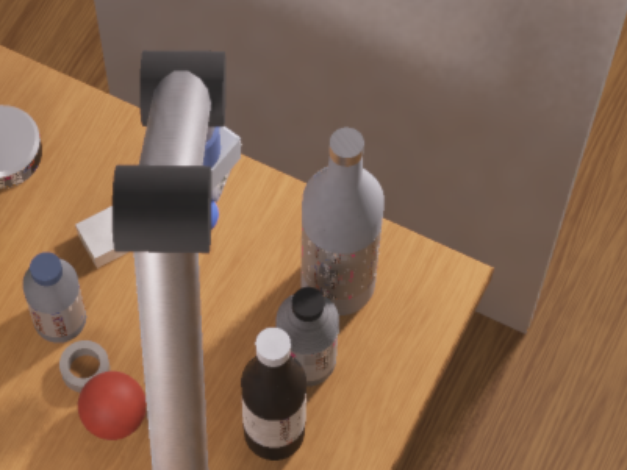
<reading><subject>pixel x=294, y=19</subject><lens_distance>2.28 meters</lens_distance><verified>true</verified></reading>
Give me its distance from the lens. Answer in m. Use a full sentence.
The distance from the camera to pixel x=294, y=19 is 2.28 meters.
